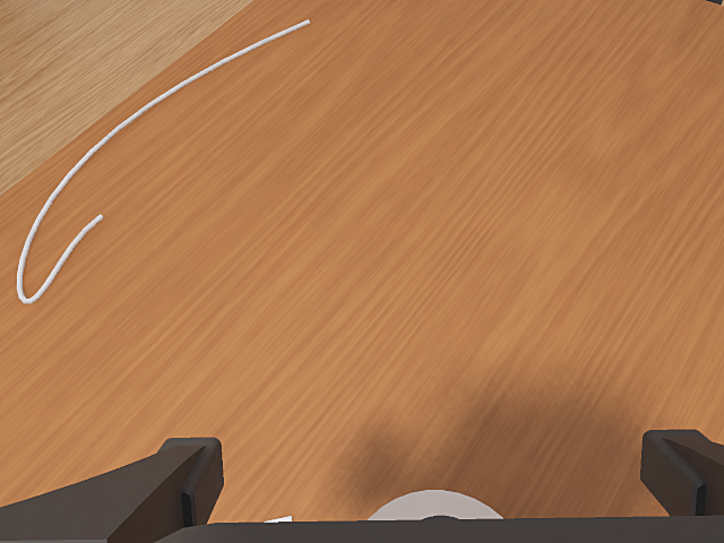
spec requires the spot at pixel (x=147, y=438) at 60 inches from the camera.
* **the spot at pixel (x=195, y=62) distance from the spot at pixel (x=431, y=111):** 8 inches.
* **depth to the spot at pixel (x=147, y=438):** 14 inches.
